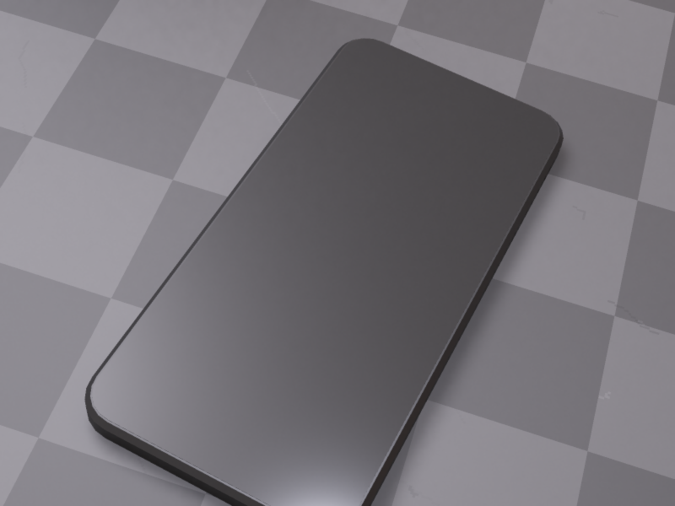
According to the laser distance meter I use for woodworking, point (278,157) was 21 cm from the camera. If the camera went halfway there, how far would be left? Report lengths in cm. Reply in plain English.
It works out to 10.5 cm.

